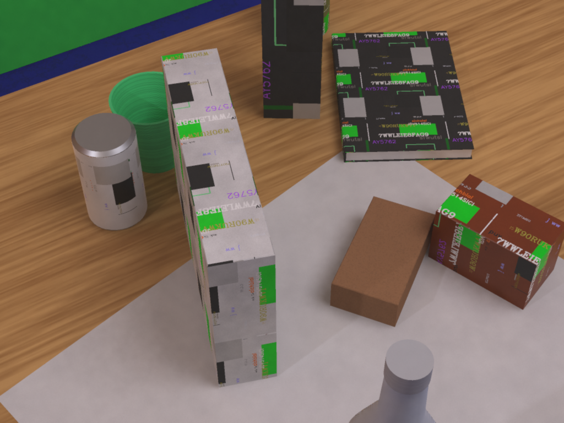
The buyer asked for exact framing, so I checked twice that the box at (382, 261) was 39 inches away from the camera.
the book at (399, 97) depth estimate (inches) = 47
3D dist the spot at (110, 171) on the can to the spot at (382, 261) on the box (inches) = 12
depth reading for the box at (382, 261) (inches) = 39
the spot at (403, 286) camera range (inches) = 38
